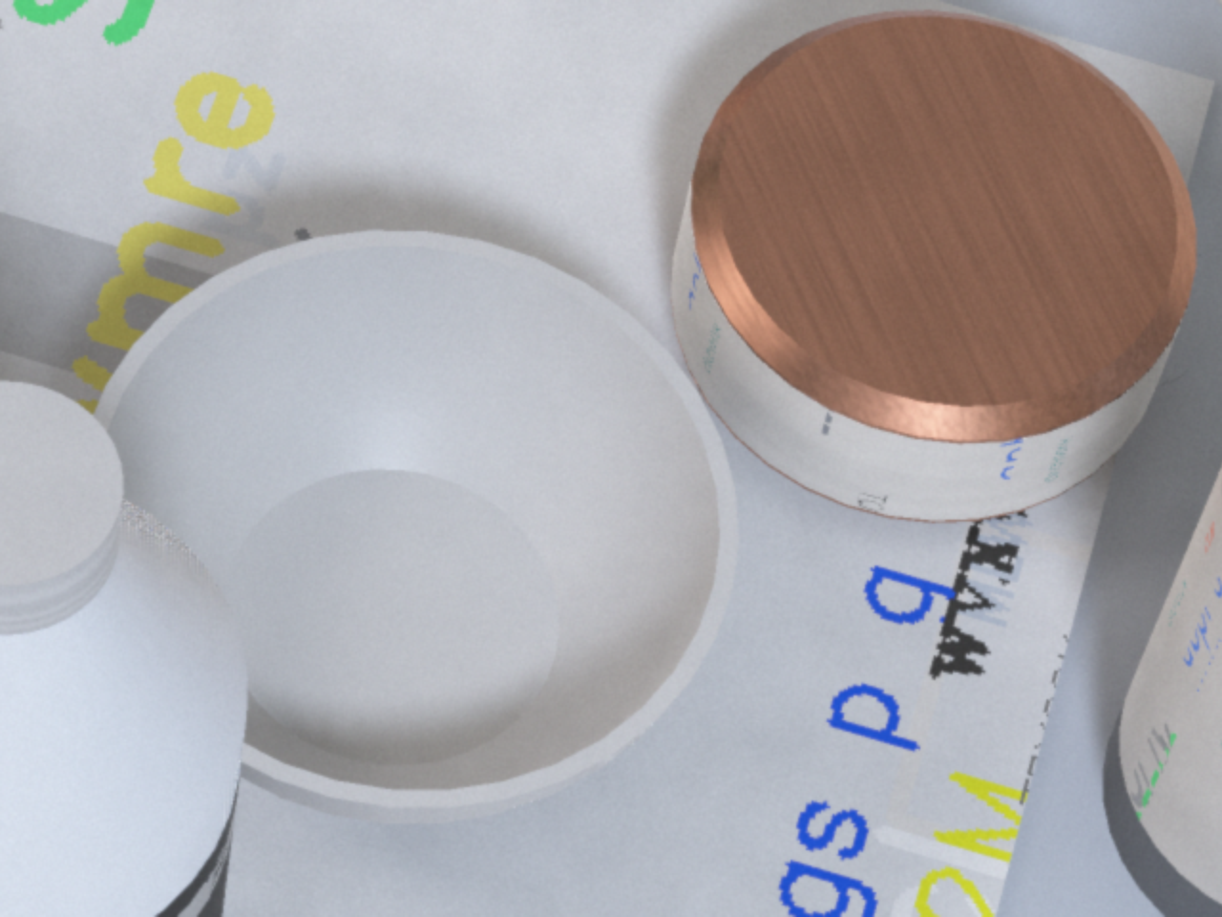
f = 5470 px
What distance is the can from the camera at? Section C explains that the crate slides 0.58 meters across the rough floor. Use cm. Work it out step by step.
Actual size ≈ 8.3 cm
Edge pixels: (686, 205), (1177, 328)
Apparent size = √((1177 − 686)² + (328 − 205)²) = 506 px
Distance from the camera = focal length × actual size ÷ apparent size = 5470 × 8.3 ÷ 506 = 89.7 cm
